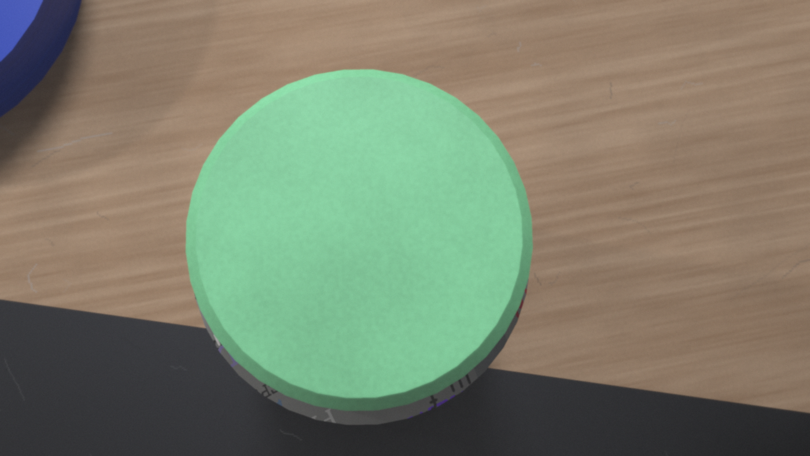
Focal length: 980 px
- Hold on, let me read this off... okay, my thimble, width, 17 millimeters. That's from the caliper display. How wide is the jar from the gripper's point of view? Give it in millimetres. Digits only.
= 56
